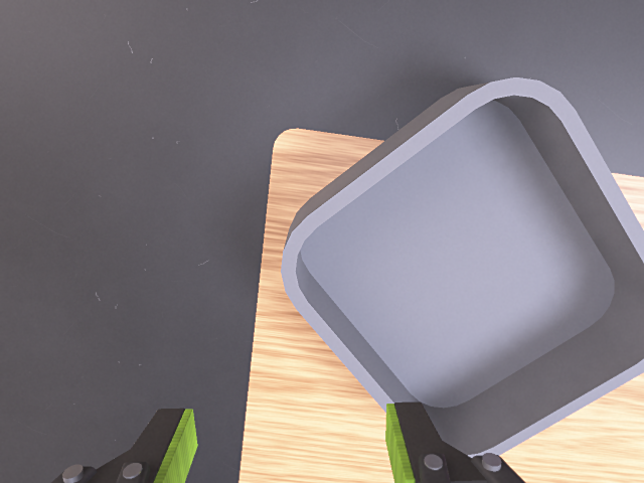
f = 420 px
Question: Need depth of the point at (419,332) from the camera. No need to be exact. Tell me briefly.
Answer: The distance between the lens and the point at (419,332) is 29 cm.

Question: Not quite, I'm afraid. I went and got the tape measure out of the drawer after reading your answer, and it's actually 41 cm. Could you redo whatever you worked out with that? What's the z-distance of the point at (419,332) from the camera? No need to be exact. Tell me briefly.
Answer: The z-distance from the camera to the point at (419,332) is 41 cm.

